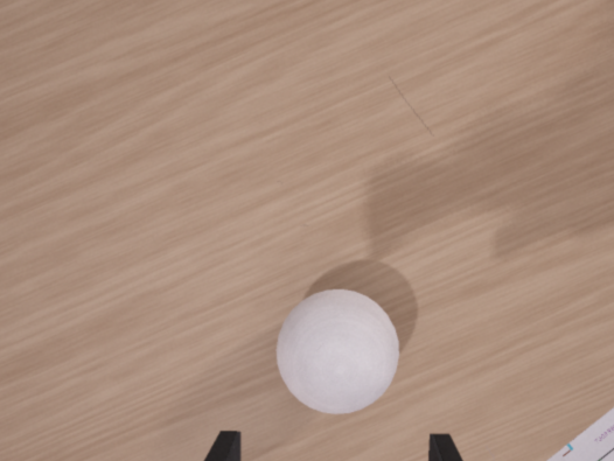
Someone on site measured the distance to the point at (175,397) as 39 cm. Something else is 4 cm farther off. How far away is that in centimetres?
43
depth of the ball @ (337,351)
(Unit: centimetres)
30
